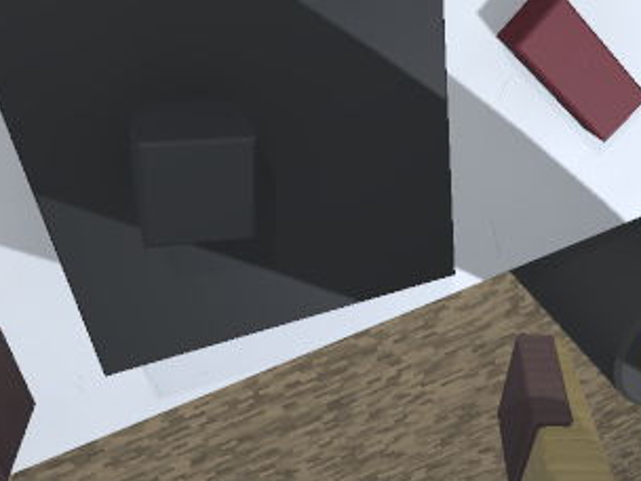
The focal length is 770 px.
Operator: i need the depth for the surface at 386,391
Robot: Roughly 160.5 cm
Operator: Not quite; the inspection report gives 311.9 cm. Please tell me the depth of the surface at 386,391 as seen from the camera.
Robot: 311.9 cm
